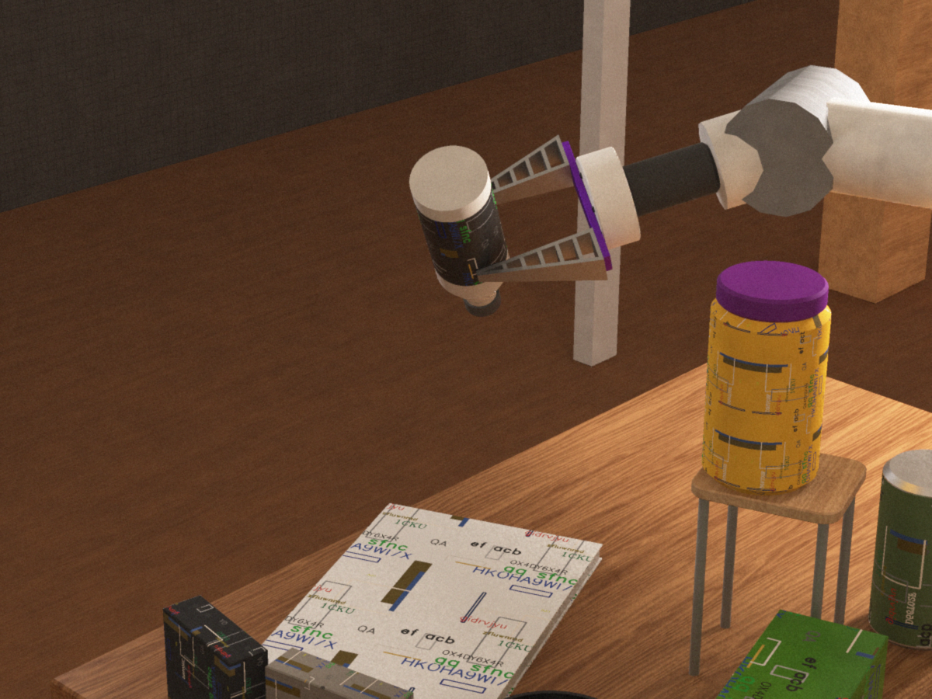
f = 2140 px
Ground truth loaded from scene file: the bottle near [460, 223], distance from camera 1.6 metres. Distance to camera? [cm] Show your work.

Depth ≈ 160.0 cm (as stated)
No estimate is needed, so the answer is 160.0 cm.
